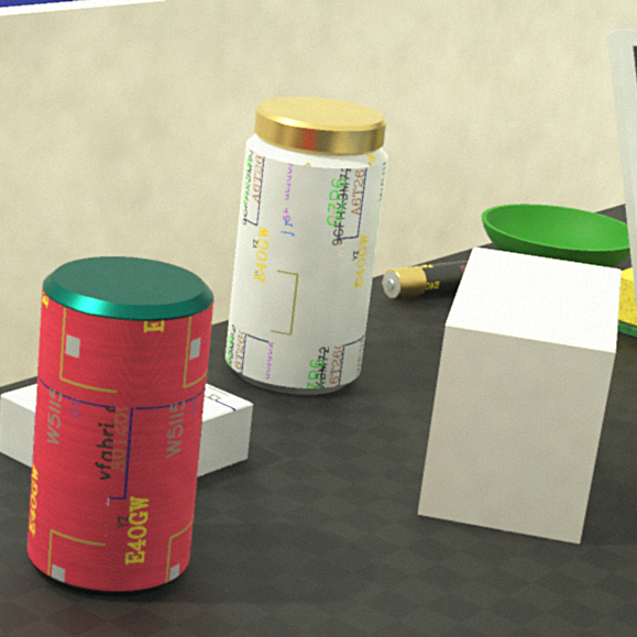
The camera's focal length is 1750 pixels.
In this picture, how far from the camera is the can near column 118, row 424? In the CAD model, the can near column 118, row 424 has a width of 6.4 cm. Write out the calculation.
True span ≈ 6.4 cm (from the question)
Endpoints: (35, 420), (200, 433)
Apparent span = √((200 - 35)² + (433 - 420)²) = 166 px
Depth = focal length · true span / apparent span = 1750 · 6.4 / 166 = 67.5 cm
